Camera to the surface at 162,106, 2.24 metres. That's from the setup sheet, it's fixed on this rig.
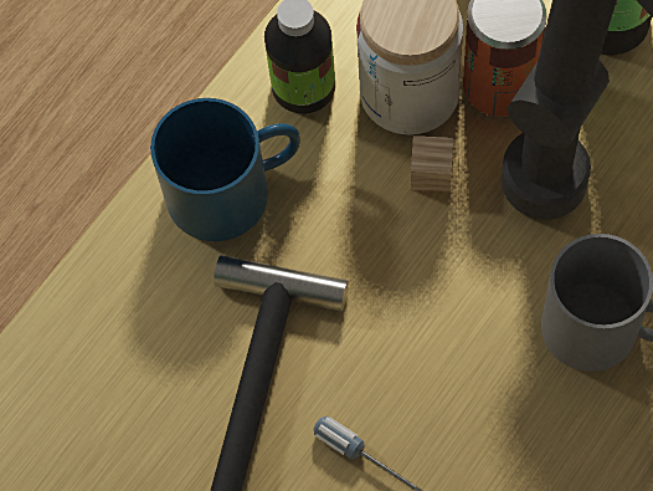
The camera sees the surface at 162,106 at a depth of 2.24 metres.
